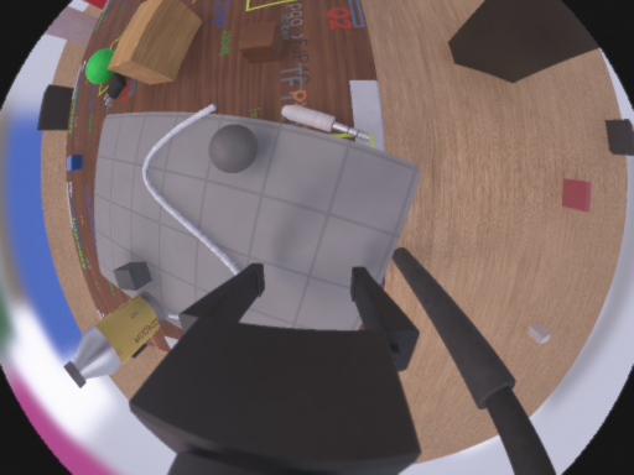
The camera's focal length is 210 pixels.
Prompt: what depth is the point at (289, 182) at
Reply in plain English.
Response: About 17.1 cm.

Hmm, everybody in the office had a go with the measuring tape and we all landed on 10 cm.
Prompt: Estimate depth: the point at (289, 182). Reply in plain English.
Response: The depth is 10 cm.

